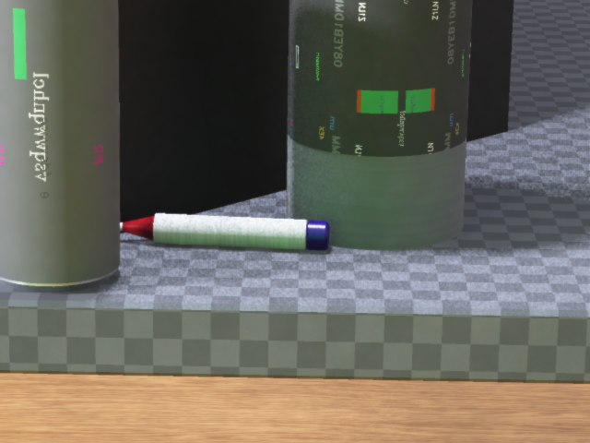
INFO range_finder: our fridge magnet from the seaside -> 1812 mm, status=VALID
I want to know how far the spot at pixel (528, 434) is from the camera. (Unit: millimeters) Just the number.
2478

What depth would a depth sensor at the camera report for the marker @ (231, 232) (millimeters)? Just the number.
888

